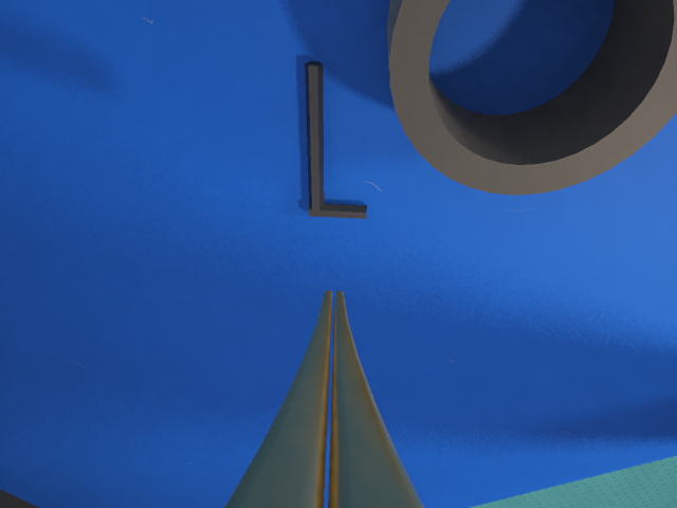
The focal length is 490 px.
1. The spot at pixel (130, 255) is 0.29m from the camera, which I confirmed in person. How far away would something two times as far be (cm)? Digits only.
58
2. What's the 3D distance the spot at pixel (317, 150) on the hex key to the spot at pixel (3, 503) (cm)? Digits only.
51.5
